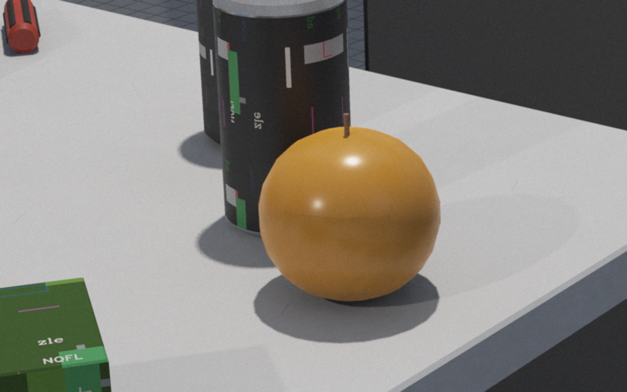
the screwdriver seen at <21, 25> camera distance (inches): 49
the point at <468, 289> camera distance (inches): 35
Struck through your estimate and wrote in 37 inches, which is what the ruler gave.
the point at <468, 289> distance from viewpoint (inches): 37
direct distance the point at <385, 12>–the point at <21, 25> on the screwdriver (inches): 52
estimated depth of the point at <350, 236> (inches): 35
